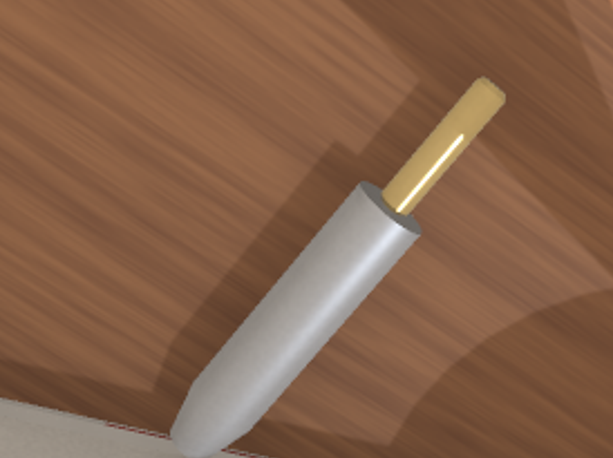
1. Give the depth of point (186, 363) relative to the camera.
13 centimeters
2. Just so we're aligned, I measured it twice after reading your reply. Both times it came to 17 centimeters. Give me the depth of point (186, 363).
17 centimeters
